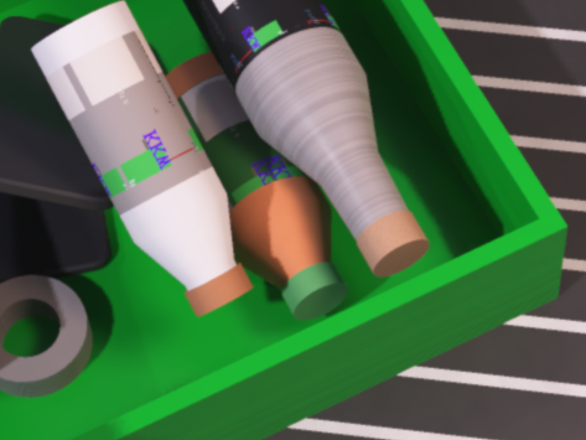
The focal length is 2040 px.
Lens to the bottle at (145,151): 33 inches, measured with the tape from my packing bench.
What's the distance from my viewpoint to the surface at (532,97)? Depth: 38 inches.
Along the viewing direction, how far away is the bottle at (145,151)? 33 inches from the camera.
